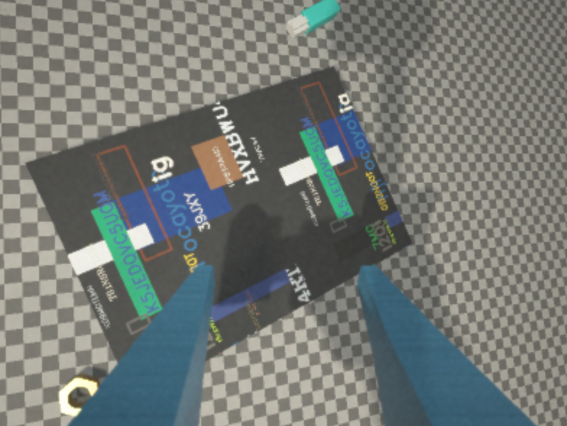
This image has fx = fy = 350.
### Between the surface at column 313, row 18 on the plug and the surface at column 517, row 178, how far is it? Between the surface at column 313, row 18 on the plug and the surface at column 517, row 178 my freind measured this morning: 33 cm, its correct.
33 cm

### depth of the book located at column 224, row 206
29.3 cm

